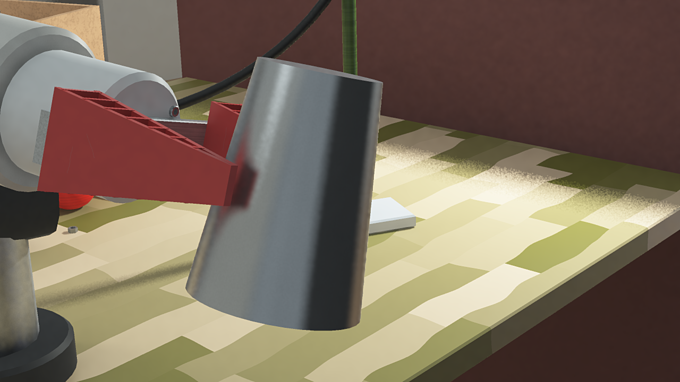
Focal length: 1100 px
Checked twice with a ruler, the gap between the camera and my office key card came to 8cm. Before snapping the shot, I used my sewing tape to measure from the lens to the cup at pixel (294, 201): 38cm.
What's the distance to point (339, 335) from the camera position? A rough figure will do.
99cm
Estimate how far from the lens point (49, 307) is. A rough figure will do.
106cm
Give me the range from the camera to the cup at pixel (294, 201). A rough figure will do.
38cm
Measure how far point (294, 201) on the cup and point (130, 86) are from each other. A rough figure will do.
10cm
